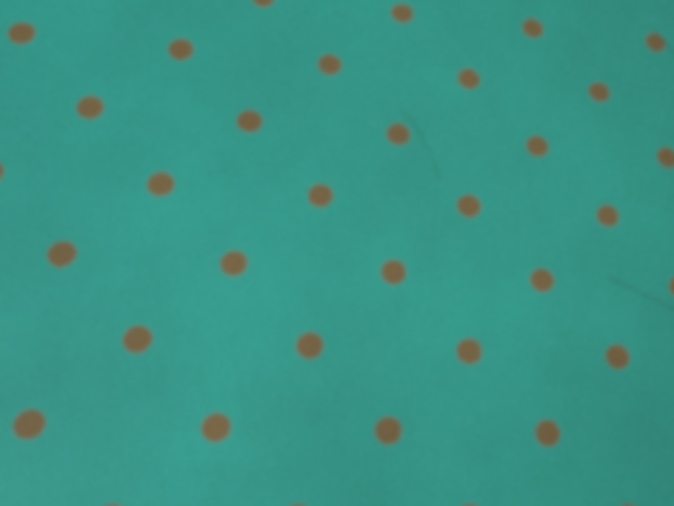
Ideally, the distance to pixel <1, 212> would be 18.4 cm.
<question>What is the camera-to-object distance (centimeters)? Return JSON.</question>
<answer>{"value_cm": 21.3}</answer>
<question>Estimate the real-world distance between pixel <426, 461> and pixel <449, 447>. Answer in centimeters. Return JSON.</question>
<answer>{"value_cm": 0.6}</answer>
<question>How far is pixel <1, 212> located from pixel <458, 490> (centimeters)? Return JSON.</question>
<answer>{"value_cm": 12.2}</answer>
